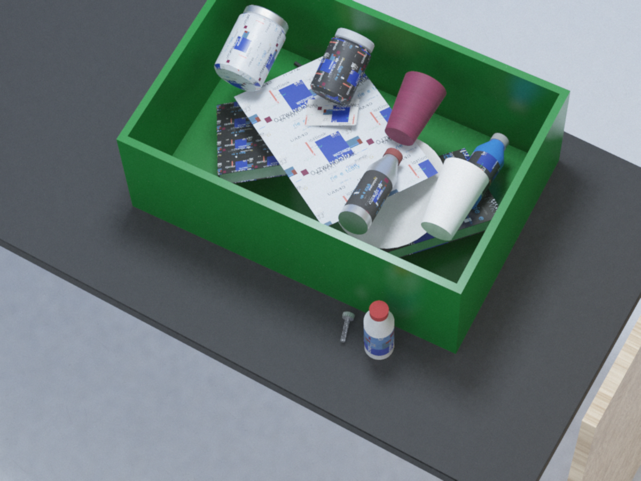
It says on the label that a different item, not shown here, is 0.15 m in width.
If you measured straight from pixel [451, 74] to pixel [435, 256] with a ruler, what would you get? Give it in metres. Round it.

0.3

